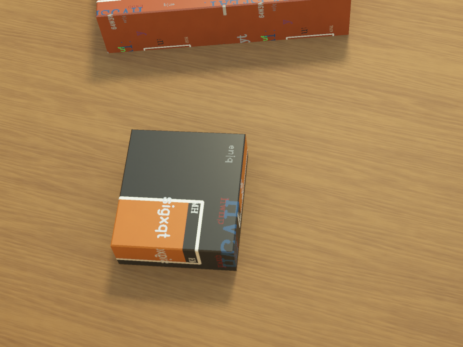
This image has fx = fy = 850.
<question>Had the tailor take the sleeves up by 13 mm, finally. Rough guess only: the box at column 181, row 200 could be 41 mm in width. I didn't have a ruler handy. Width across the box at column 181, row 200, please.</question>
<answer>74 mm wide.</answer>
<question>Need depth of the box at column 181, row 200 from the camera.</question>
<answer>The box at column 181, row 200 sits about 503 mm away.</answer>
